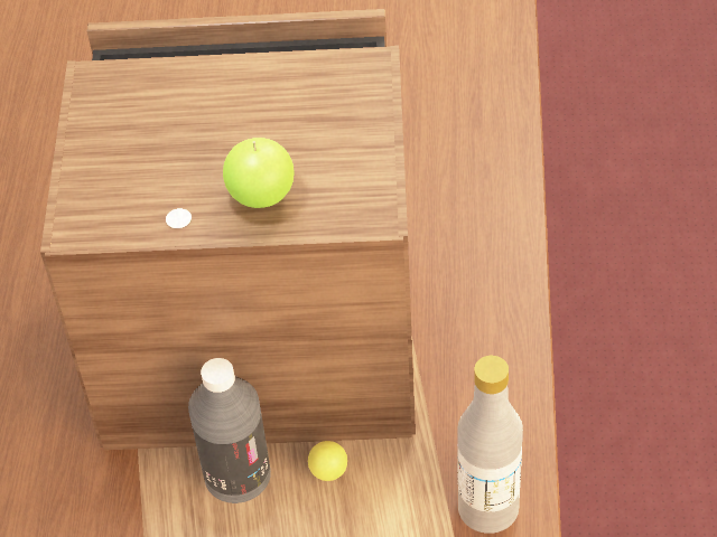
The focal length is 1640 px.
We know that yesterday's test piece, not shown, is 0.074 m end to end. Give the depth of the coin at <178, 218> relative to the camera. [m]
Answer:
1.46
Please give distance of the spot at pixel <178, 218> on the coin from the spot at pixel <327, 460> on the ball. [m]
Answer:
0.31
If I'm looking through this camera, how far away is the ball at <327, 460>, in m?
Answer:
1.62
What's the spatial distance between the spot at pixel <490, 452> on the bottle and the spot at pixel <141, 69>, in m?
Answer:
0.5
